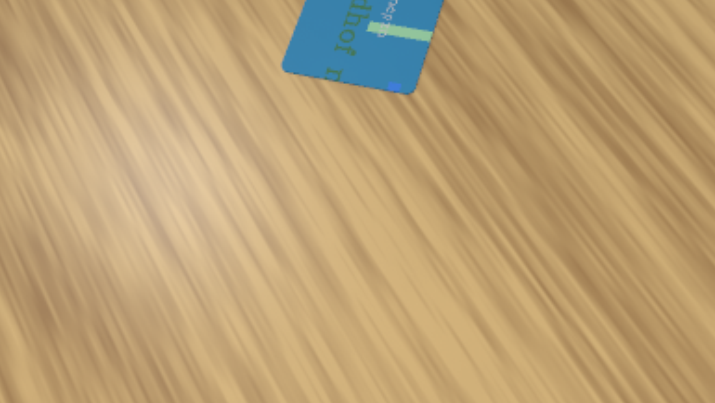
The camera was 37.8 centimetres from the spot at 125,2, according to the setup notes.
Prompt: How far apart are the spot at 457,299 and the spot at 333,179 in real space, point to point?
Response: 6.5 centimetres

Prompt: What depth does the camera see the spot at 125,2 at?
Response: 37.8 centimetres

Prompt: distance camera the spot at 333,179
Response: 32.8 centimetres

